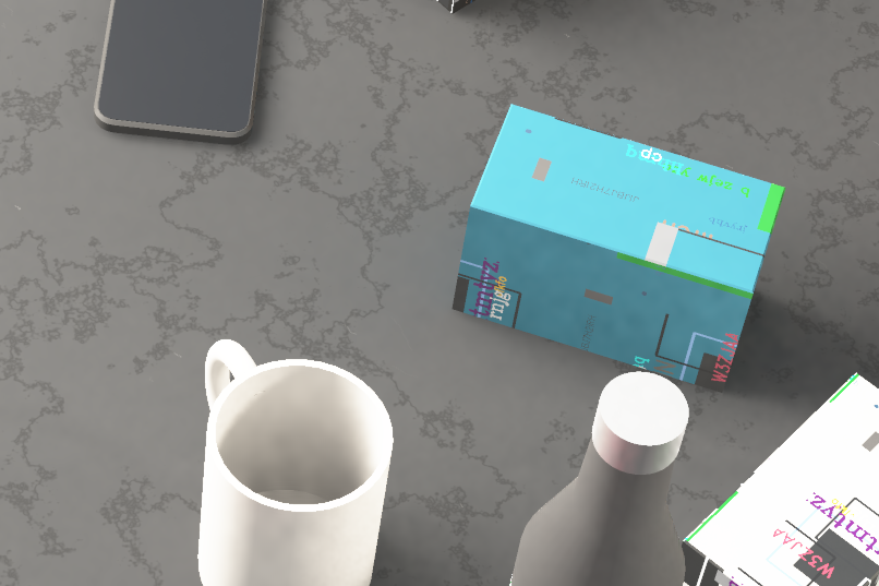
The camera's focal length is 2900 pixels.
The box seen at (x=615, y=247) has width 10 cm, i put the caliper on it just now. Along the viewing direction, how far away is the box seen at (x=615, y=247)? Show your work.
Physical size ≈ 10.0 cm (from the question)
Opposite edges: (472, 202), (752, 289)
Size in the image = √((752 - 472)² + (289 - 202)²) = 293 px
Distance from the camera = focal length · physical size / size in the image = 2900 · 10.0 / 293 = 99.0 cm
